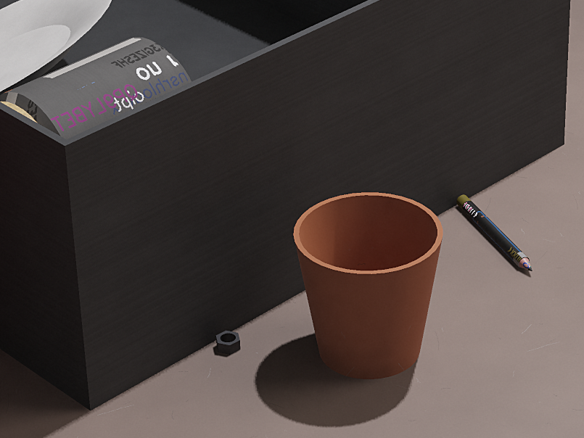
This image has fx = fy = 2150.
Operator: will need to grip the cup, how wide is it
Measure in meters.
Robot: 0.073
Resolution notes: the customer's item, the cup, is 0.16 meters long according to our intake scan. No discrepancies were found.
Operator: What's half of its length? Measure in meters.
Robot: 0.08
